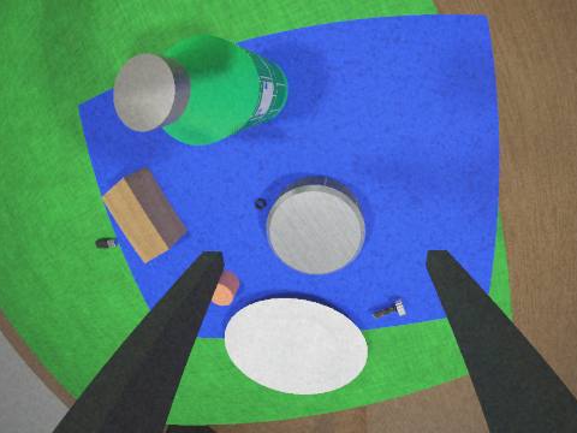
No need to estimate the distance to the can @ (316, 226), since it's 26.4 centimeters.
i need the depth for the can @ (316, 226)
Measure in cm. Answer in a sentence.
The answer is 26.4 centimeters.
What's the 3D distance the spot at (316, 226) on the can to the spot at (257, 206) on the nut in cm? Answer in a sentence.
I get 6.9 centimeters.
